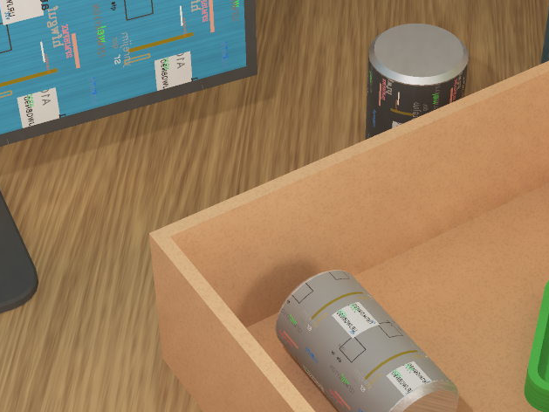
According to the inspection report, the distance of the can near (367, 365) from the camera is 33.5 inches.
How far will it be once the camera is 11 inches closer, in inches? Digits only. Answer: 22.5
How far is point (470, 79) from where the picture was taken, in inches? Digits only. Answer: 45.8
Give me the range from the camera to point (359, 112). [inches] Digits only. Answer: 44.7
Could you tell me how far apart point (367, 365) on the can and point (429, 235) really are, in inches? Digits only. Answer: 7.5
